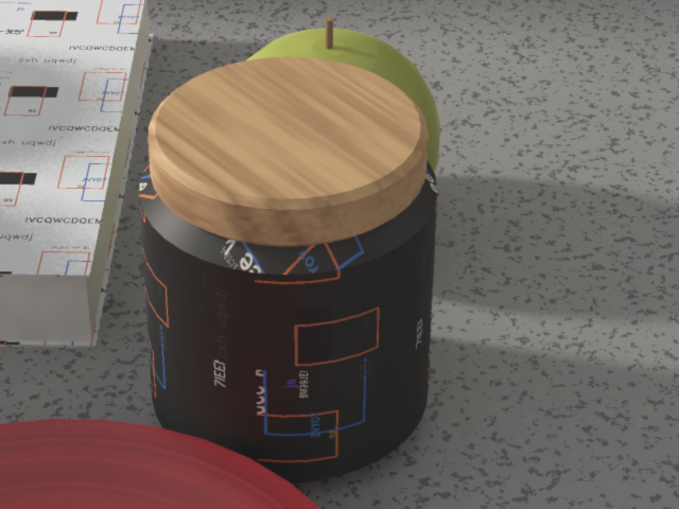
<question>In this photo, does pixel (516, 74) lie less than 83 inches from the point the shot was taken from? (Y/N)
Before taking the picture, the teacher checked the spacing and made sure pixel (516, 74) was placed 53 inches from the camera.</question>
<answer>Y</answer>
